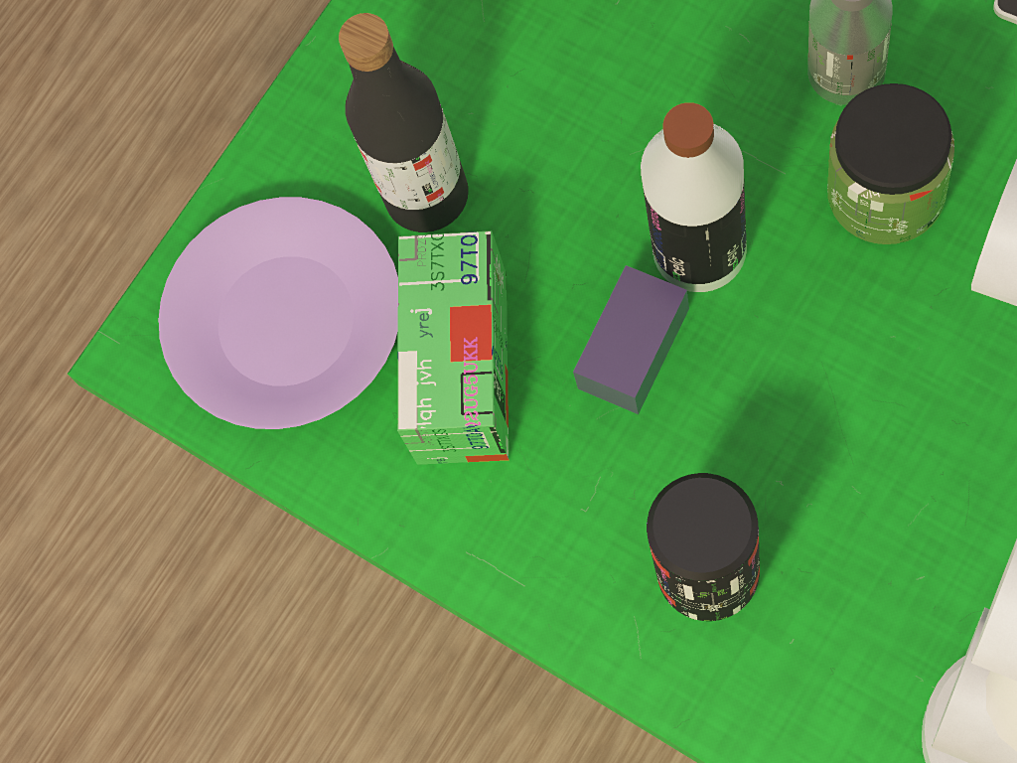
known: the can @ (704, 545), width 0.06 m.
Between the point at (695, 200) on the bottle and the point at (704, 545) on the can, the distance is 0.2 m.
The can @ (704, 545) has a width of 0.06 m.
